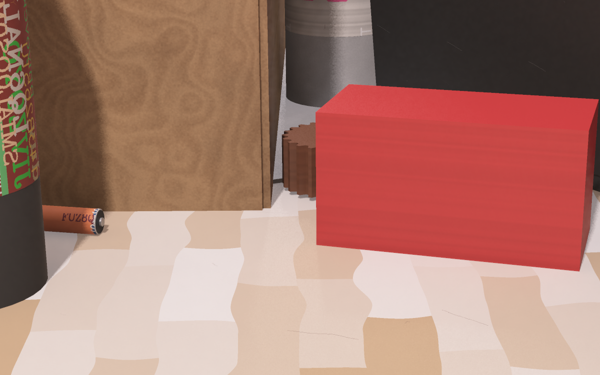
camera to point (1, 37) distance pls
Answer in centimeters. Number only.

39.5

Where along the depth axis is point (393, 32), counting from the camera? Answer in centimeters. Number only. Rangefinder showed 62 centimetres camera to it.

62

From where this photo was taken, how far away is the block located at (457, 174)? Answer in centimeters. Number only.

44.9

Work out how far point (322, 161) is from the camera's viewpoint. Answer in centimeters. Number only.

46.3

